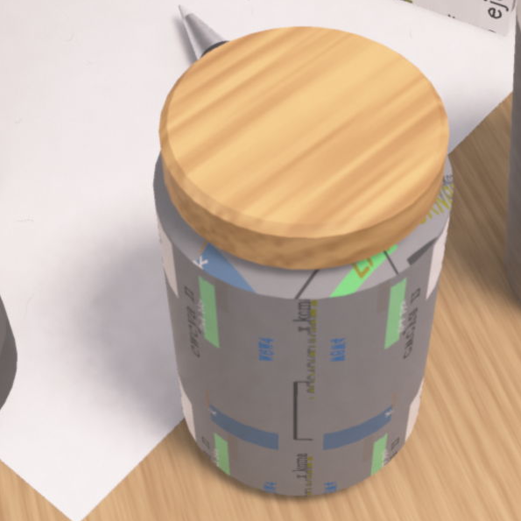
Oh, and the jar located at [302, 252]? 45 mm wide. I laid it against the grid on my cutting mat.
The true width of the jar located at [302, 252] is 45 mm.
